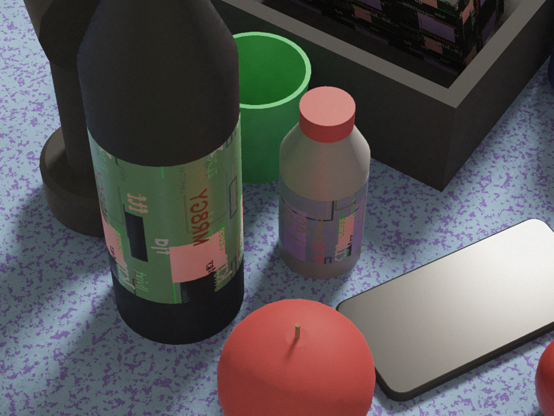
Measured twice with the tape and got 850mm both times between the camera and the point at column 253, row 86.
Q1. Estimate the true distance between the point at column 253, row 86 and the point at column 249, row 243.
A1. Straight line: 117mm.

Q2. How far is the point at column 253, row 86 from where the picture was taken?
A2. Depth: 850mm.

